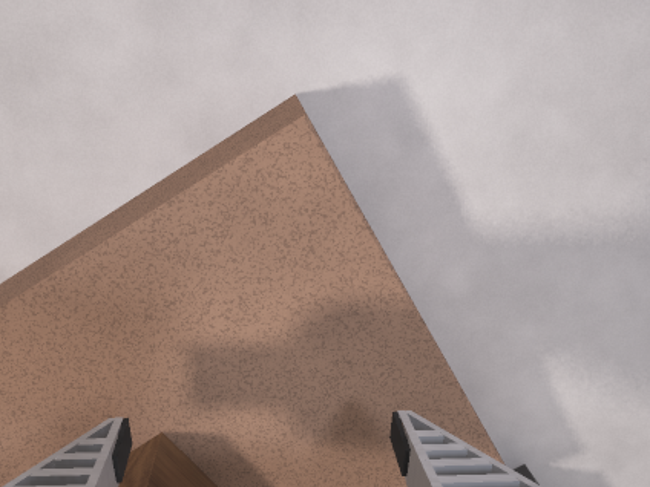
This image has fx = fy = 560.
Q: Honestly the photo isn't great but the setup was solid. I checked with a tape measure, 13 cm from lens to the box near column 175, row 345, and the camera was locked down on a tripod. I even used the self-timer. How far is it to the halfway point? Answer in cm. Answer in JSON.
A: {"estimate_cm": 6.5}
